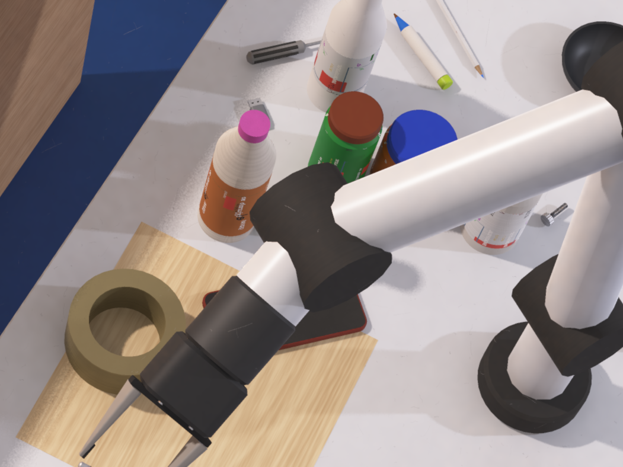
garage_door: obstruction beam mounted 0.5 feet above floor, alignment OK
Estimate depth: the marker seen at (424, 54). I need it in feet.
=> 8.9
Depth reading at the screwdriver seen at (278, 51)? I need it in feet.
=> 8.8
